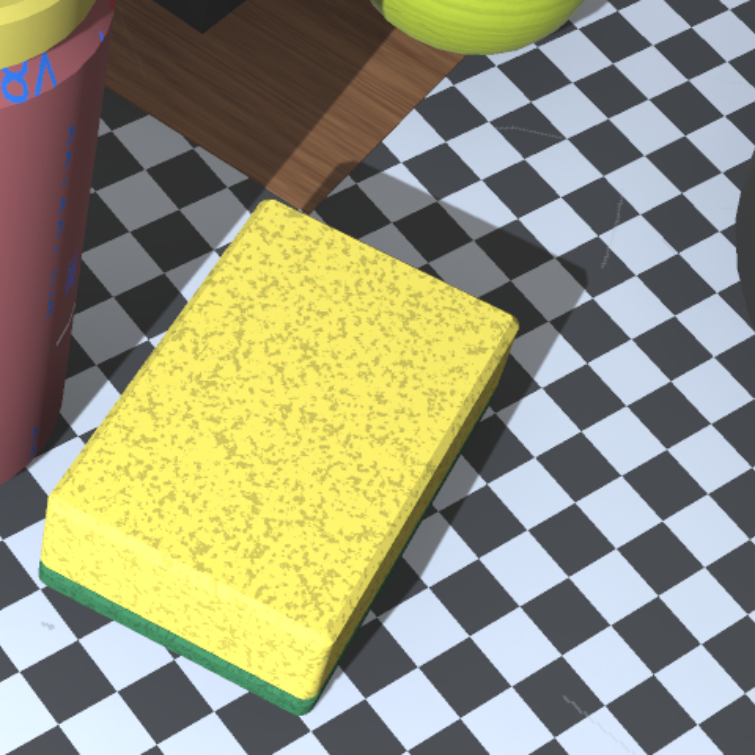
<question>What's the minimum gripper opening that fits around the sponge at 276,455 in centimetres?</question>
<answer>6.9 centimeters or so.</answer>
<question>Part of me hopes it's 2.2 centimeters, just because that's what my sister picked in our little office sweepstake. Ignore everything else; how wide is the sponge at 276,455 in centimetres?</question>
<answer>6.9 centimeters wide.</answer>
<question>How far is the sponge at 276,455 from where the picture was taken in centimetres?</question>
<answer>51.2 centimeters from the camera.</answer>
